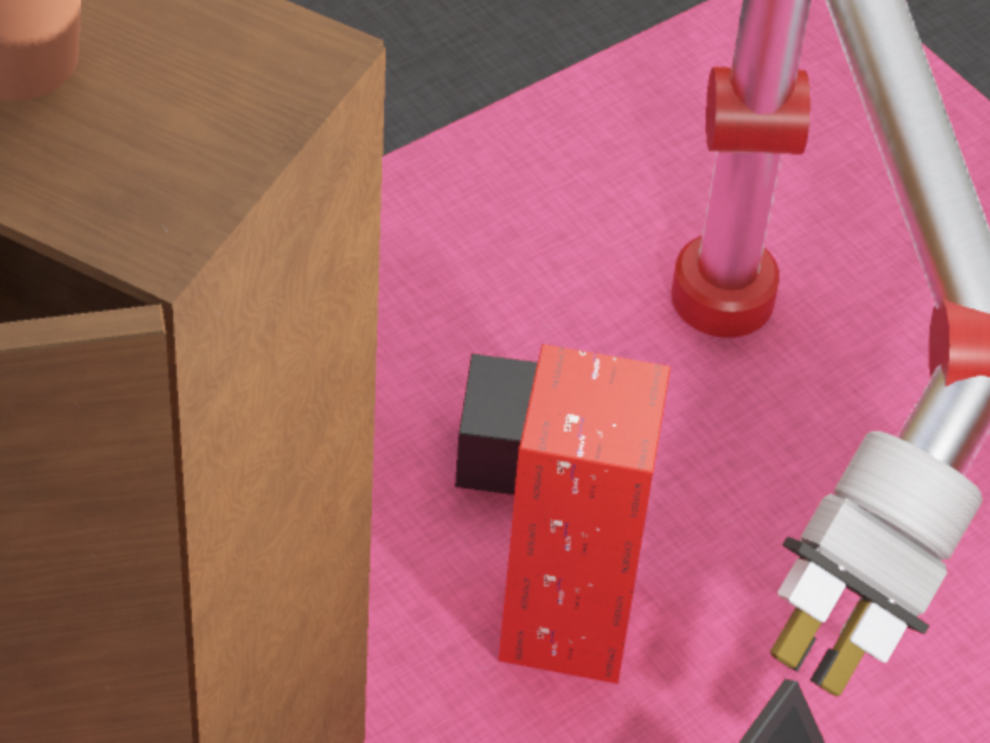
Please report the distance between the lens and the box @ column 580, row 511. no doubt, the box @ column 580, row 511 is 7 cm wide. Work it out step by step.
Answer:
Physical size = 7.0 cm (from the question)
Endpoints: (513, 502), (643, 524)
Size in the image = √((643 - 513)² + (524 - 502)²) = 132 px
Focal length ≈ 2500 px
Distance = focal length × physical size / size in the image = 2500 × 7.0 / 132 = 132.6 cm
